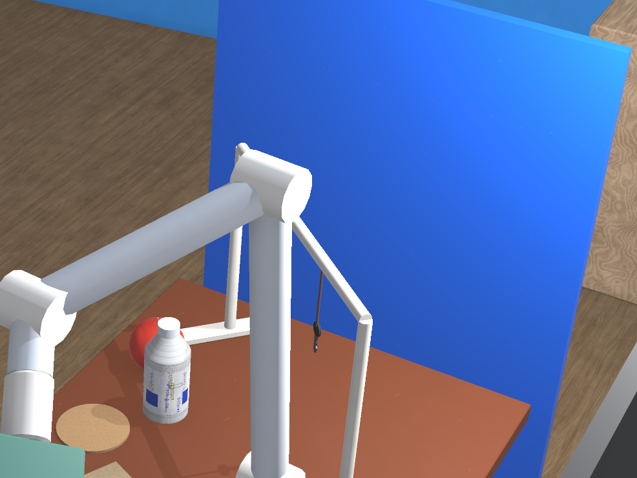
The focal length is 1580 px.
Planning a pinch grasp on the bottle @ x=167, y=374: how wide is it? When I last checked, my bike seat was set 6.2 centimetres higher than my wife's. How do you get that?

Depth ≈ 212.0 cm
Endpoints: (144, 369), (189, 371)
Apparent size = √((189 − 144)² + (371 − 369)²) = 45 px
Physical size = depth × apparent size ÷ focal length = 212.0 × 45 ÷ 1580 = 6.0 cm
